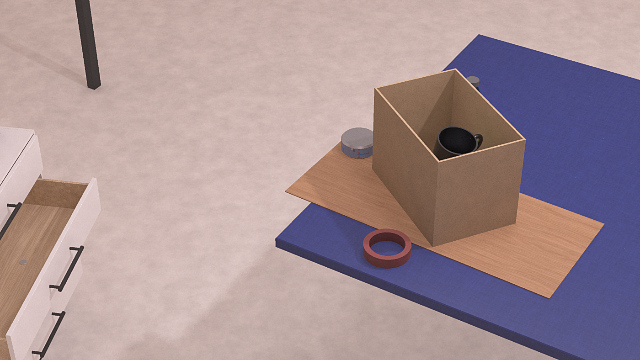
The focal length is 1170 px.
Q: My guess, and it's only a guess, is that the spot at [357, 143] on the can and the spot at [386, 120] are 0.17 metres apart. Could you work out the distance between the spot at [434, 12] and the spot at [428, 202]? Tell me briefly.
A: It's about 2.62 metres.
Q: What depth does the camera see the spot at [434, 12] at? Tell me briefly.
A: I'd say 4.92 metres.
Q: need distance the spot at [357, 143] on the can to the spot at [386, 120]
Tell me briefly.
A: About 0.19 metres apart.
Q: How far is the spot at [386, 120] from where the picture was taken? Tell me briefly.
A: Close to 2.52 metres.
